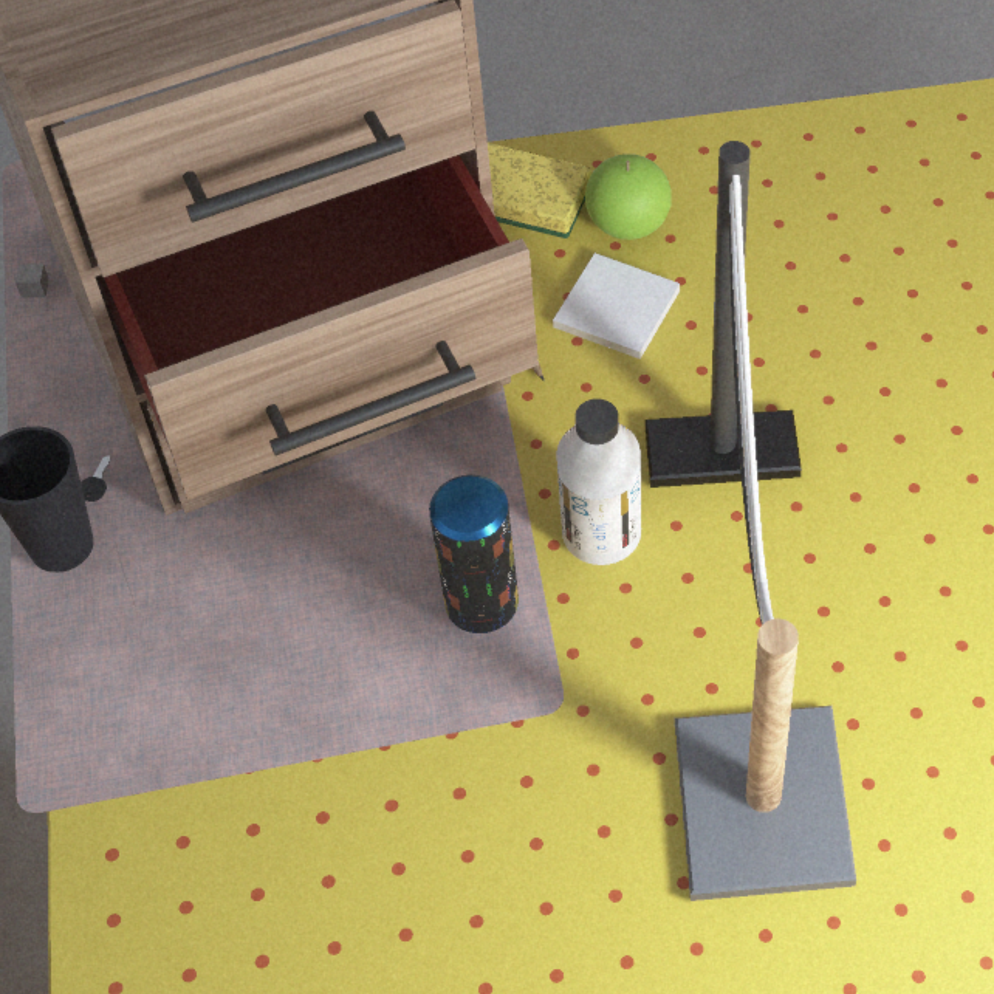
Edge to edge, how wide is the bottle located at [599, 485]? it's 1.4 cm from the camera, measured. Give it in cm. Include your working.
1.4 cm can't be right, so I'll go by the picture.
Distance ≈ 145.0 cm
Opposite edges: (560, 484), (640, 478)
Apparent span = √((640 - 560)² + (484 - 478)²) = 80 px
Focal length ≈ 2060 px
Actual span = distance × apparent span / focal length = 145.0 × 80 / 2060 = 5.6 cm
